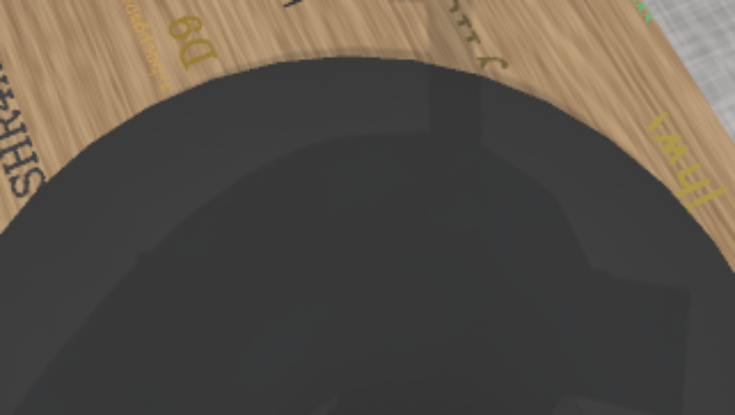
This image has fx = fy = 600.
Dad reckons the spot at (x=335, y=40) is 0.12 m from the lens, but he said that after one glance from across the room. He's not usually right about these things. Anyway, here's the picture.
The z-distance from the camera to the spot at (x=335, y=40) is 0.225 m.
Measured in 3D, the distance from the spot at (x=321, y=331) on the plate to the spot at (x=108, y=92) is 0.114 m.
